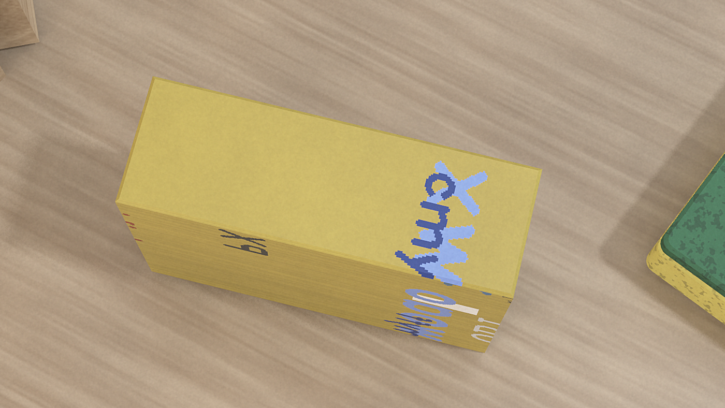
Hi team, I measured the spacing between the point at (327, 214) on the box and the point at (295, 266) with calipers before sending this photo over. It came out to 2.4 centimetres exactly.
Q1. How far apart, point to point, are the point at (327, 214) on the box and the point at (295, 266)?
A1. 2.4 centimetres

